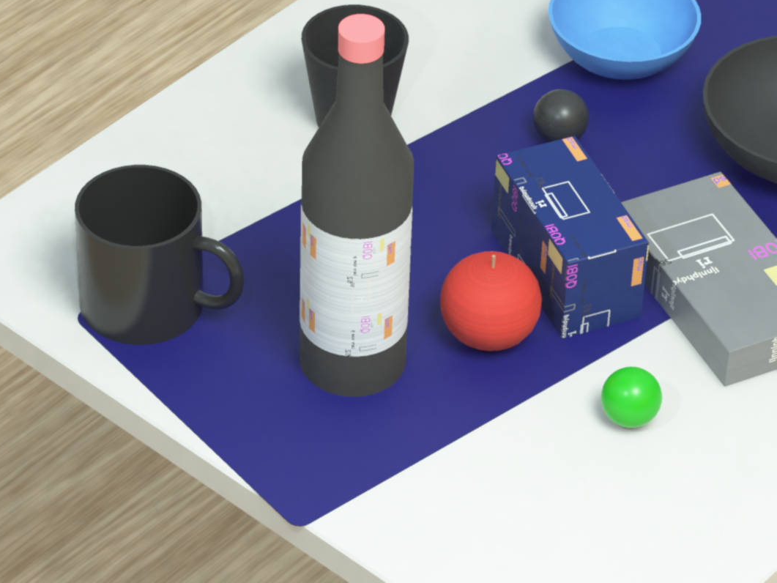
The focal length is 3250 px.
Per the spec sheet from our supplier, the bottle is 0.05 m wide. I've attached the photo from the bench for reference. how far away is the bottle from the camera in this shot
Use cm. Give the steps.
Actual span ≈ 5.0 cm, as given
Edge pixels: (301, 204), (411, 206)
Span in the image = √((411 - 301)² + (206 - 204)²) = 110 px
Depth = focal length × actual span / span in the image = 3250 × 5.0 / 110 = 147.7 cm
